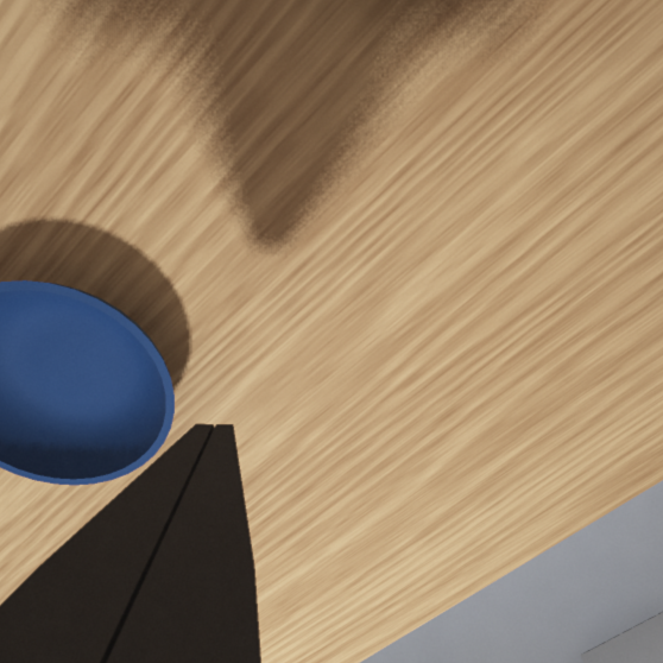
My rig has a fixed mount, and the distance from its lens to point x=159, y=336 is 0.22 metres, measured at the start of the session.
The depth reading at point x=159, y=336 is 0.22 metres.
